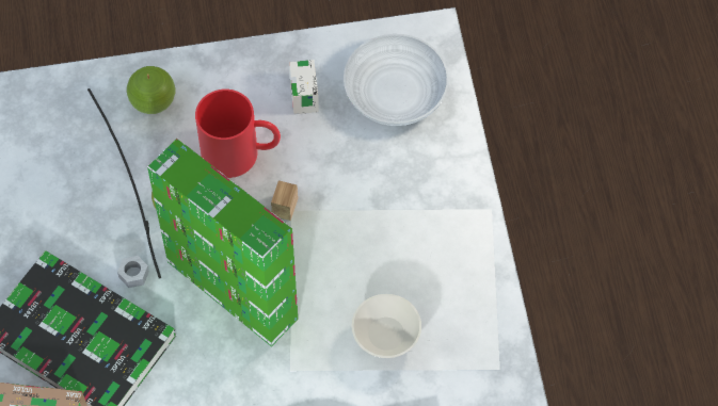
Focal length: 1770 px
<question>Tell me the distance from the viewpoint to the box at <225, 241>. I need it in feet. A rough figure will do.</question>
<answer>8 ft</answer>
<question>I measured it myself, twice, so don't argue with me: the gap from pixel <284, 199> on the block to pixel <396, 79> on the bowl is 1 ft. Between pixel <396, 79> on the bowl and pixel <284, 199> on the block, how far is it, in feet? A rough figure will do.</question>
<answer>1 ft</answer>
